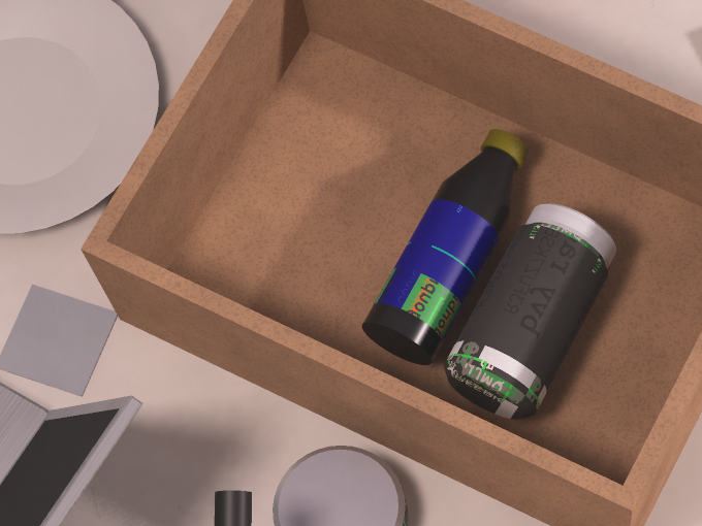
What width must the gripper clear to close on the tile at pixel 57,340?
0.2 feet or so.
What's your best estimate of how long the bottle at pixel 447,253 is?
0.6 feet, roughly.
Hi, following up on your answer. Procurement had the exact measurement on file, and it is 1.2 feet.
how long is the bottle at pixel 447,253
It's 1.2 feet long.
